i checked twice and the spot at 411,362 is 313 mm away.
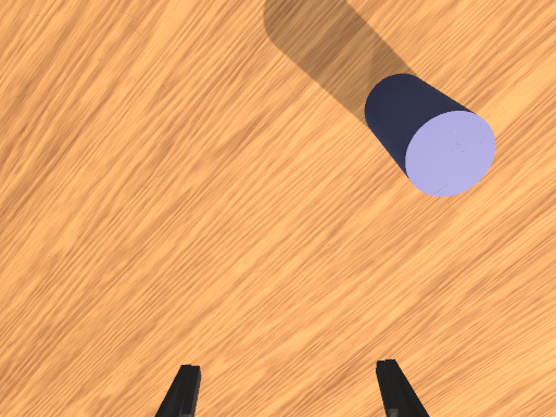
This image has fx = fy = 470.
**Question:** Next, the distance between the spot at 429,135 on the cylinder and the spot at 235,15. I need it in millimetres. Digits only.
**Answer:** 102

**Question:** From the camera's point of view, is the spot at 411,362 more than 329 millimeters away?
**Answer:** No.

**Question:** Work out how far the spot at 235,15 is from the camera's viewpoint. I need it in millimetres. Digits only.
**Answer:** 208

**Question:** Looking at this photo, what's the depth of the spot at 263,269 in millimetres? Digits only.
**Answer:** 271

